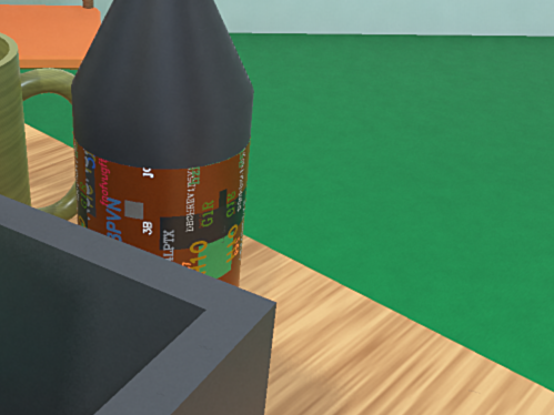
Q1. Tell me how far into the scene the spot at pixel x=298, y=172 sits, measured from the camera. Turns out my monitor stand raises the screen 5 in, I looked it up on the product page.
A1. 86.4 in.

